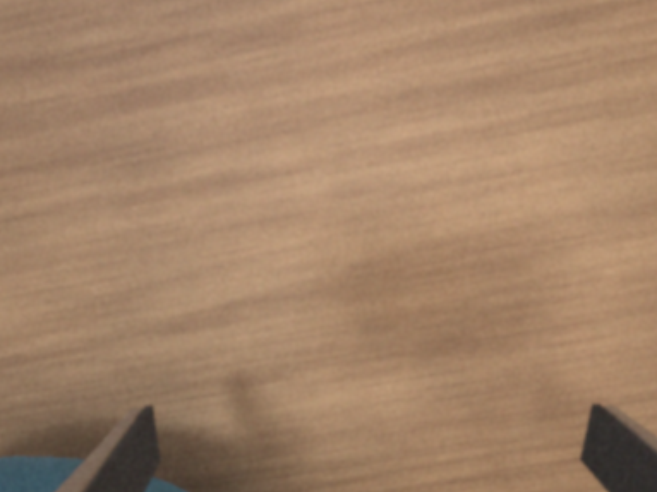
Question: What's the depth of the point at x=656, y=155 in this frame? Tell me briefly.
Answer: Close to 12 cm.

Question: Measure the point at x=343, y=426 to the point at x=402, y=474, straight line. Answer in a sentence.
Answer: It's about 2.4 cm.

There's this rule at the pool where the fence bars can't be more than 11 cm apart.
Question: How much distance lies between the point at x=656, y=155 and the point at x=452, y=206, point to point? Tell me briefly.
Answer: Somewhere around 4.9 cm.

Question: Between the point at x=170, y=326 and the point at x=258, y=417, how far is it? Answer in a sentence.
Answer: I'd say 3.6 cm.

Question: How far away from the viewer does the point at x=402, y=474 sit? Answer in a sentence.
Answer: That's 13.3 cm.

